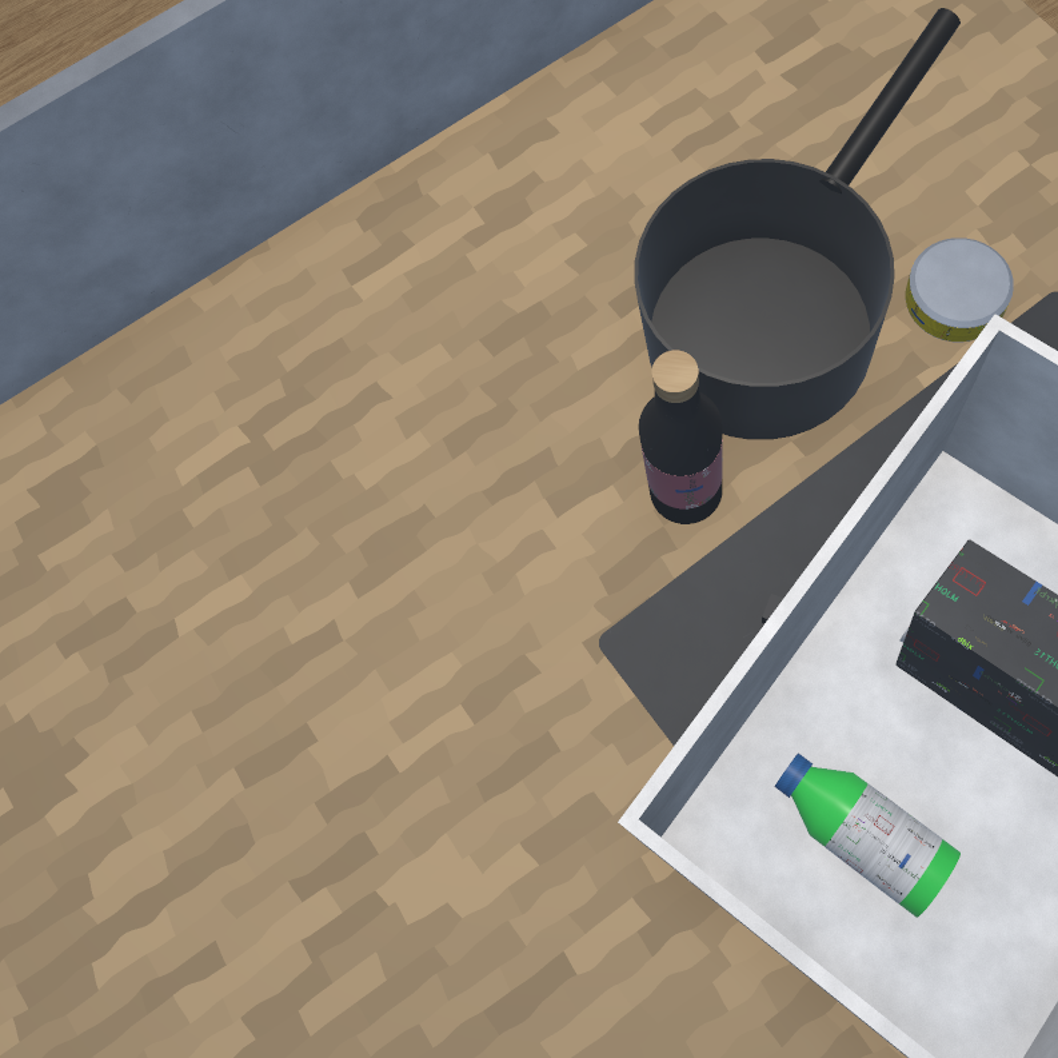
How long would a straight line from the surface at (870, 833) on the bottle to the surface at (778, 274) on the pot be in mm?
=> approx. 475 millimetres
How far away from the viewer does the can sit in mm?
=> approx. 997 millimetres
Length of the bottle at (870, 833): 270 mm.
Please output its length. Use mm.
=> 270 millimetres
